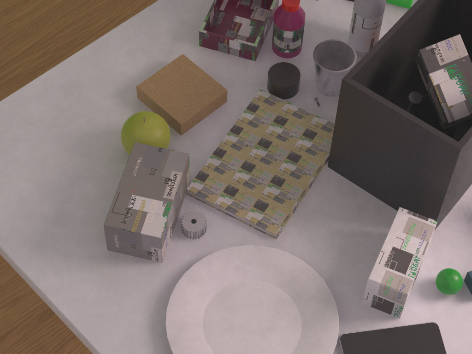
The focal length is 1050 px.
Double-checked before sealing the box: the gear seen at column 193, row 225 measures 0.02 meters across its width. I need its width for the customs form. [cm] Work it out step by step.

True span = 2.0 cm, as given
There's nothing to calculate: the width is 2.0 cm.
